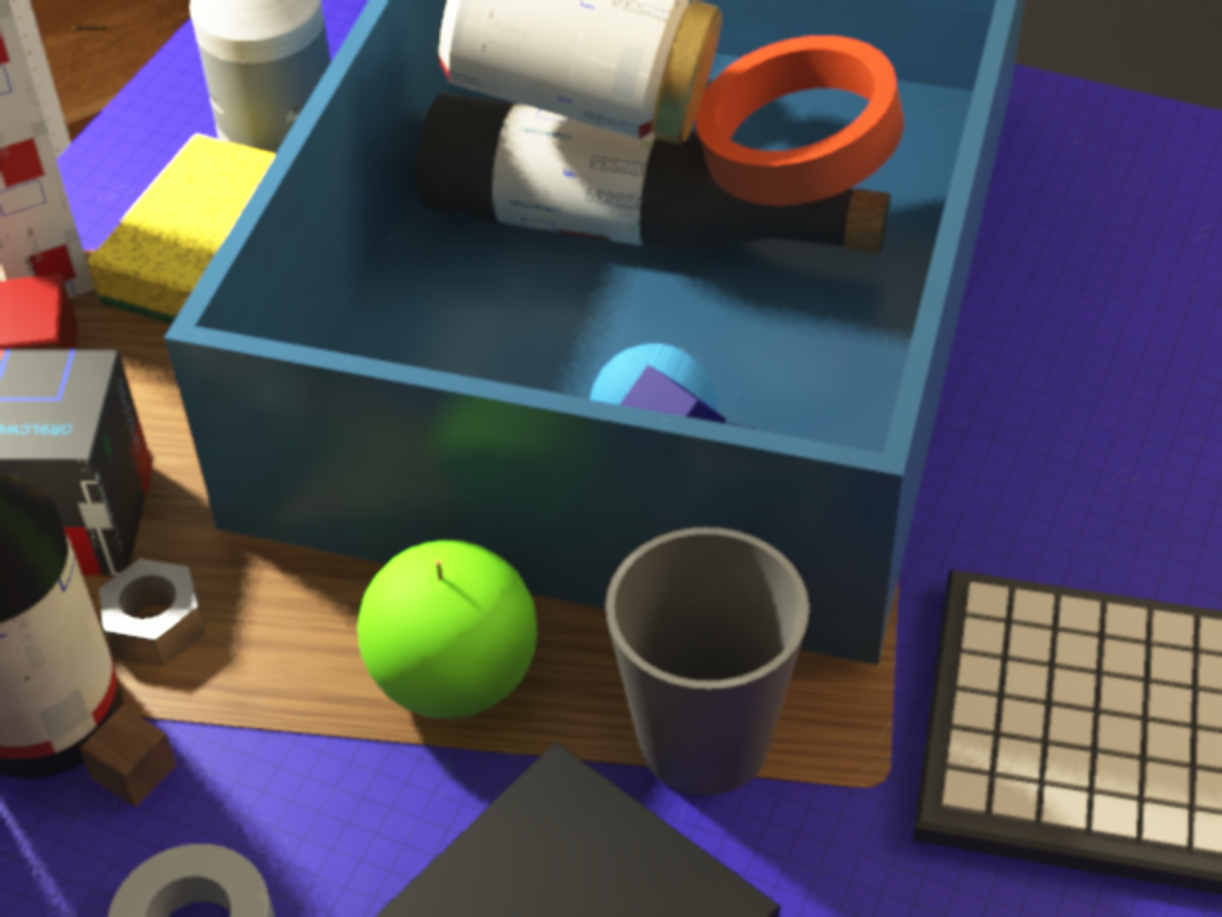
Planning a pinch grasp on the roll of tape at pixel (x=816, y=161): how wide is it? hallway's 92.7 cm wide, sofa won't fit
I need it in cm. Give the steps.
Depth ≈ 91.2 cm
Edges: (702, 145), (899, 96)
Span in pixels = √((899 - 702)² + (145 - 96)²) = 203 px
Focal length ≈ 1970 px
True span = depth × span in pixels / focal length = 91.2 × 203 / 1970 = 9.4 cm
